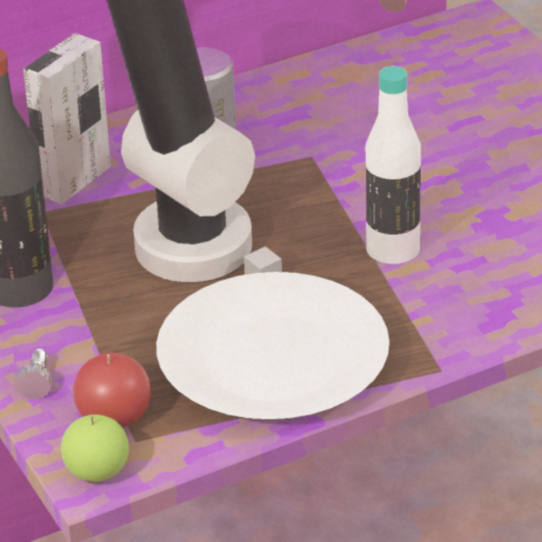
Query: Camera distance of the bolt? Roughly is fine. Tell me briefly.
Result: Looks like 2.3m.
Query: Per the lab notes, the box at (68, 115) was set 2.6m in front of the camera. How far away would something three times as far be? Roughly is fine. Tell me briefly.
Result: That would be 7.8m.
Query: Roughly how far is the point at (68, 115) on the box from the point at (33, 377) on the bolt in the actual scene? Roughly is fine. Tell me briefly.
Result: It comes to 0.4m.
